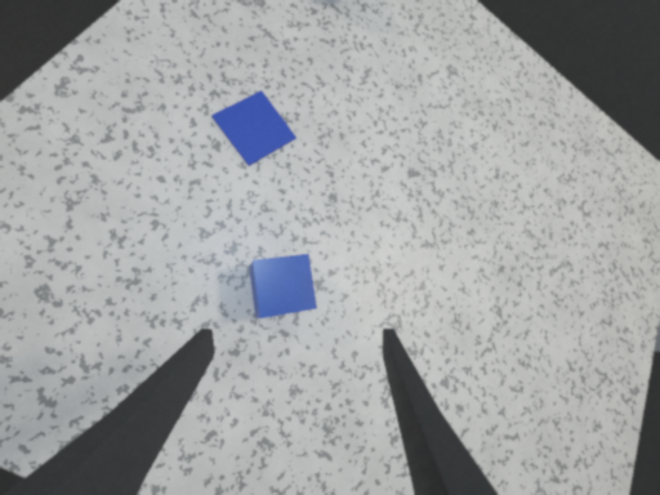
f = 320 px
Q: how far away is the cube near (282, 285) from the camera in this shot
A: approximately 11 in
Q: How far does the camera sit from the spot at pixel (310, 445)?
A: approximately 12.2 in
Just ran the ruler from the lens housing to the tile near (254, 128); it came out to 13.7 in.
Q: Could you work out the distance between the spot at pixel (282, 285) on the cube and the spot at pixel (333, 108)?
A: approximately 9.1 in
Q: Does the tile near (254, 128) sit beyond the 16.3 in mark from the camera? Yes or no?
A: no
